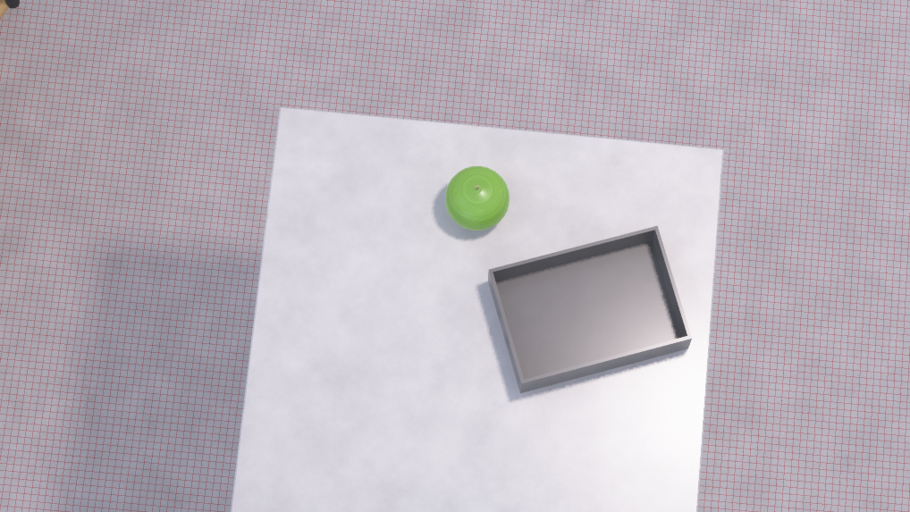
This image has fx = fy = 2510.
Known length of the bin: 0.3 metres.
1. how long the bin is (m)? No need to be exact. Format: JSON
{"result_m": 0.3}
